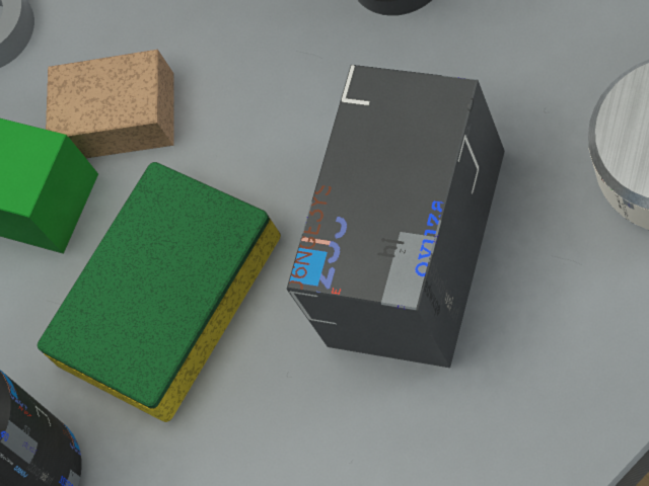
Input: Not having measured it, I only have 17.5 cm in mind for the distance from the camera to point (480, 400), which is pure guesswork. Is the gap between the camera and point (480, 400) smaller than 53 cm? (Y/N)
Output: N
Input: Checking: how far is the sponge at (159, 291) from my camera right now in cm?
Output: Looks like 95.5 cm.
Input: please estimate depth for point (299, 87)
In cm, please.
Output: Looks like 101.5 cm.
